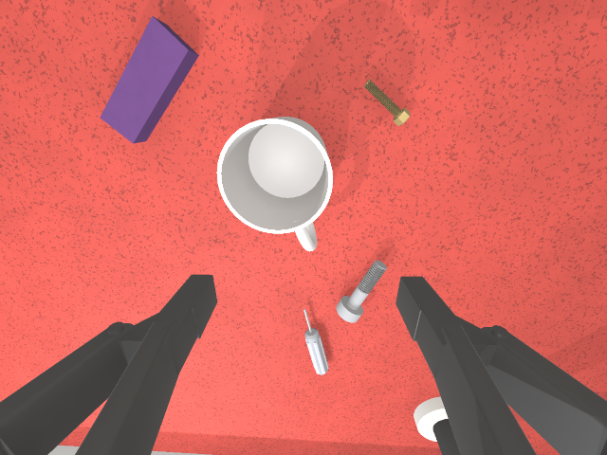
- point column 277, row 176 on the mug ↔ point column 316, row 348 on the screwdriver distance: 0.23 meters
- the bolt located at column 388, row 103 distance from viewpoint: 0.222 meters
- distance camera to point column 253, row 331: 0.355 meters
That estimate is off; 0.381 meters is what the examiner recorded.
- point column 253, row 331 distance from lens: 0.381 meters
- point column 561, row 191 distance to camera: 0.276 meters
